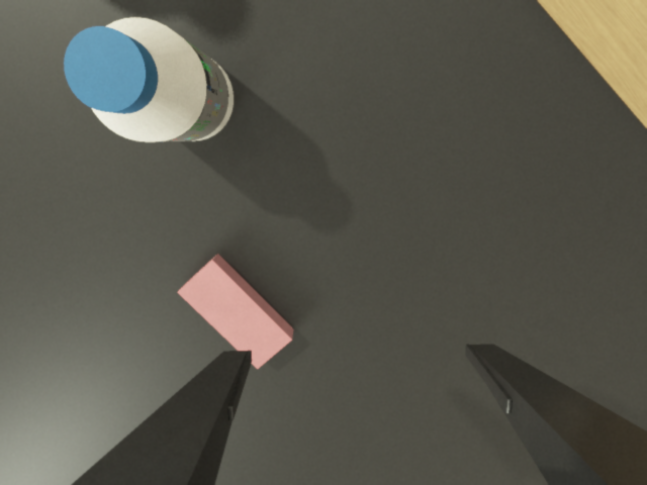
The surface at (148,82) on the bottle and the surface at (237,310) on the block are 0.16 m apart.
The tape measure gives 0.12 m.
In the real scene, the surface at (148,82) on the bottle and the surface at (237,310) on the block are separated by 0.12 m, point to point.
